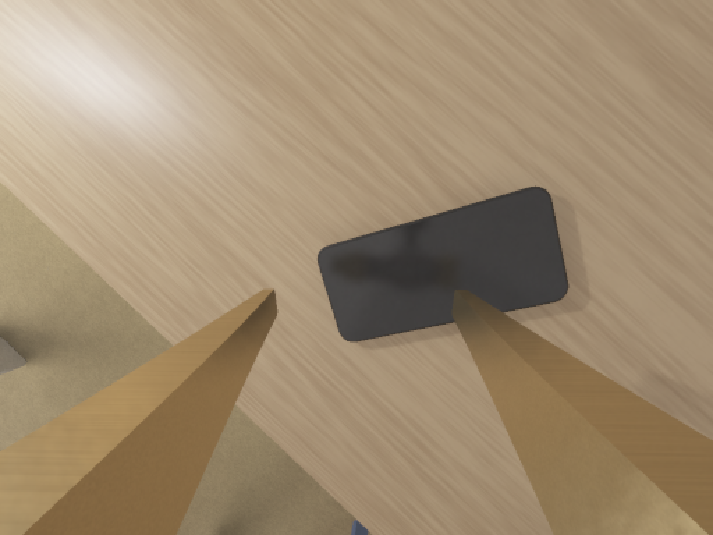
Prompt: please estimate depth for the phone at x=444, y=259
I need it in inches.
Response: Approx. 6.9 inches

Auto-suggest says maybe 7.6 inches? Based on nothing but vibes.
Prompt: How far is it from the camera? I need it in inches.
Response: Approx. 6.9 inches

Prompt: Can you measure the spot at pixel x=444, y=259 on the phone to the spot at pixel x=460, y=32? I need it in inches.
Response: Approx. 5.3 inches

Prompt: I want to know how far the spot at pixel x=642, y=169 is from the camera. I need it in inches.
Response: Approx. 6.1 inches

